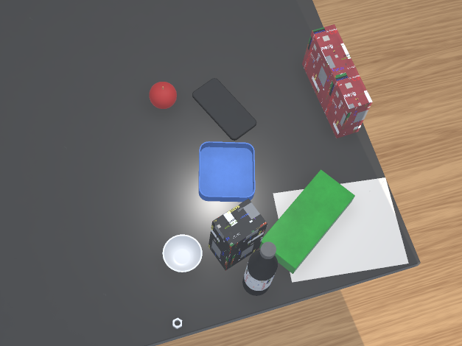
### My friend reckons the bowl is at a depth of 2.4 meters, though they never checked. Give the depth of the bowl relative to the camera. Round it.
About 1.8 meters from the camera.

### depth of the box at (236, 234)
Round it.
Somewhere near 1.7 meters.

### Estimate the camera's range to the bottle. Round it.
1.6 meters or so.

